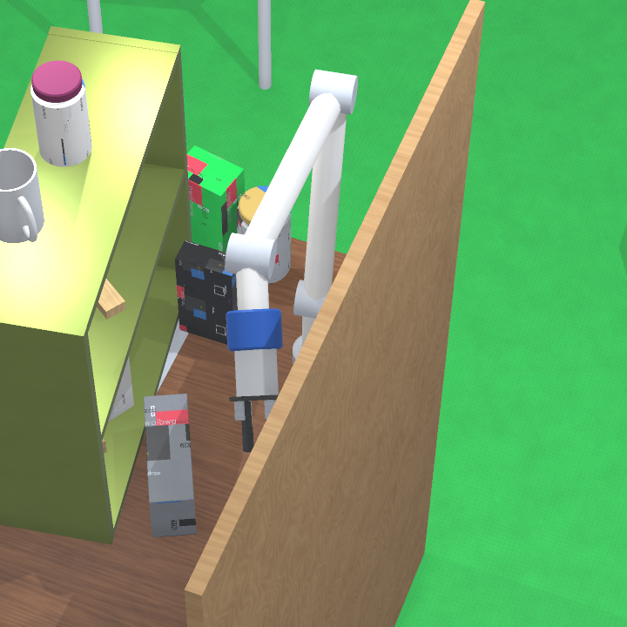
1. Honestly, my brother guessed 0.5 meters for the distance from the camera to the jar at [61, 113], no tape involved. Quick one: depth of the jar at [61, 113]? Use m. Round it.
Its depth is about 2.5 meters.
